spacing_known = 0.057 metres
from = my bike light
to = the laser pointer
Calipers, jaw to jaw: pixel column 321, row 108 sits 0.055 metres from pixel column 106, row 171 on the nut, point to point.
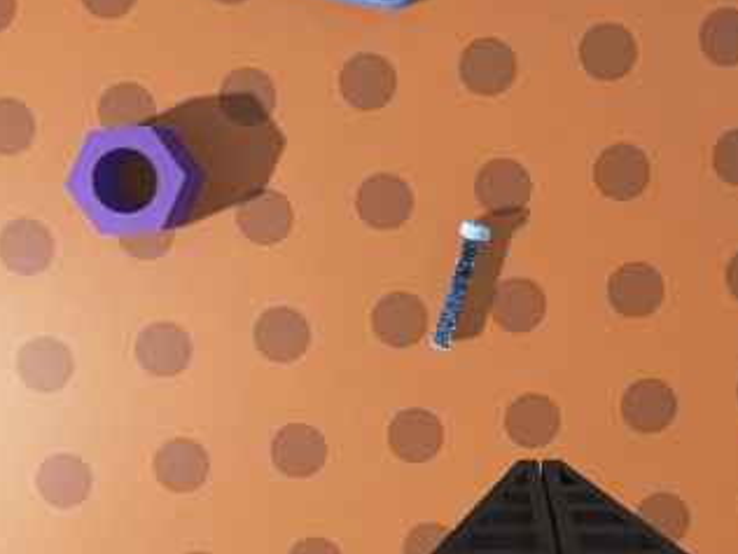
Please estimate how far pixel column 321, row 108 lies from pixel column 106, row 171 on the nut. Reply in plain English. 0.055 metres
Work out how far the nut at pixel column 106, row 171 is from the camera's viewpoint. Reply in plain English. Depth: 0.203 metres.
